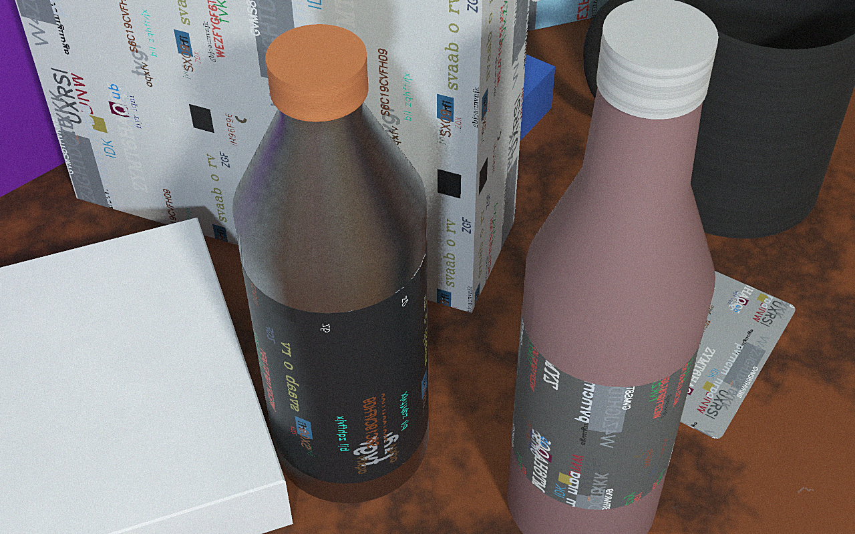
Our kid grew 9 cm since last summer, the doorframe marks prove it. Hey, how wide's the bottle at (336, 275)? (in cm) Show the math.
Depth ≈ 40.9 cm
Opposite edges: (242, 265), (427, 262)
Span in pixels = sqrt((427 - 242)^2 + (265 - 262)^2) = 185 px
Focal length ≈ 1220 px
Physical span = depth * span in pixels / focal length = 40.9 * 185 / 1220 = 6.2 cm
